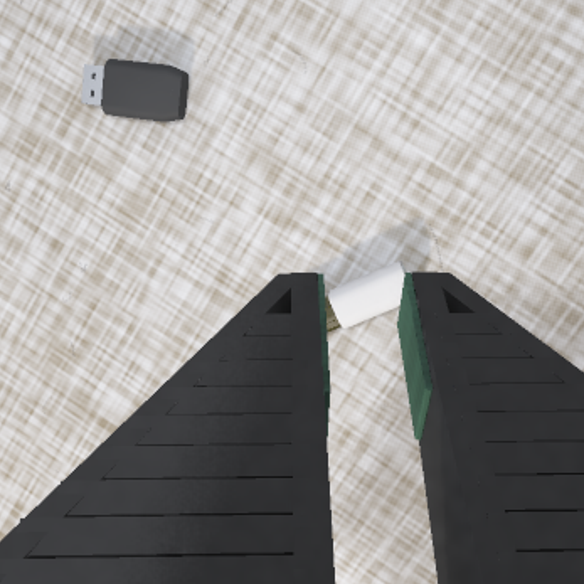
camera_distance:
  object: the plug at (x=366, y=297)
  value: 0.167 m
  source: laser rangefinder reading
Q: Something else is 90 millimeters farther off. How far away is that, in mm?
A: 257 millimeters
